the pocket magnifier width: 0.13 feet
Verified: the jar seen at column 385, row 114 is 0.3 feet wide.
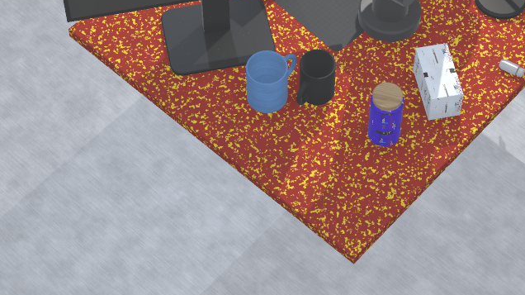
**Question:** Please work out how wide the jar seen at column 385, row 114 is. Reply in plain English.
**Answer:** 0.3 feet

